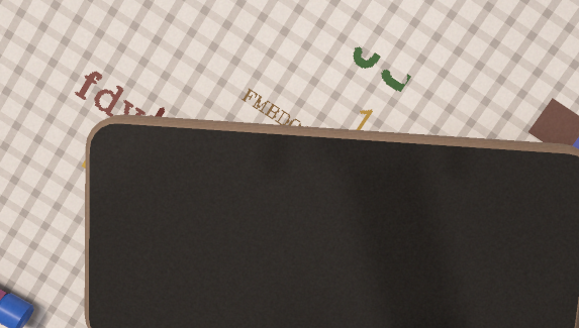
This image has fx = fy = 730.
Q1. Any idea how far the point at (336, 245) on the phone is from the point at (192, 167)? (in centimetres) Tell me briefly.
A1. approx 5.2cm

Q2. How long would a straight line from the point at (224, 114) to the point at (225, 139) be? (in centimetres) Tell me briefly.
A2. That's roughly 1.1cm.

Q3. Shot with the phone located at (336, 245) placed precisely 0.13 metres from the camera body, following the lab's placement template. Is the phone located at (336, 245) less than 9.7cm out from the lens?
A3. no

